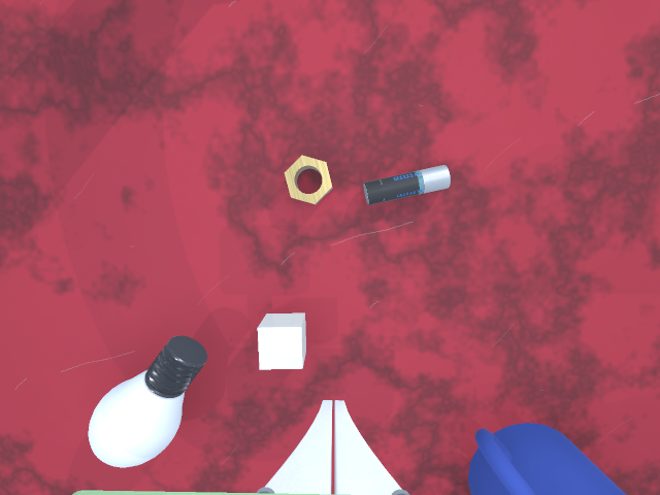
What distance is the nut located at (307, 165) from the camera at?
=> Around 18.7 cm.
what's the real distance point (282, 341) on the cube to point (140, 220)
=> Around 12.1 cm, point to point.
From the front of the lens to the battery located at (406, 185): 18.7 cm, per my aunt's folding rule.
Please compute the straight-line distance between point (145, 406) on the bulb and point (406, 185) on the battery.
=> Straight line: 19.5 cm.
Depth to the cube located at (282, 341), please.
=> 18.6 cm.
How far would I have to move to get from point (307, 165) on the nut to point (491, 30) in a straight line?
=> It comes to 13.8 cm.
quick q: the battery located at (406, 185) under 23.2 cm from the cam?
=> yep
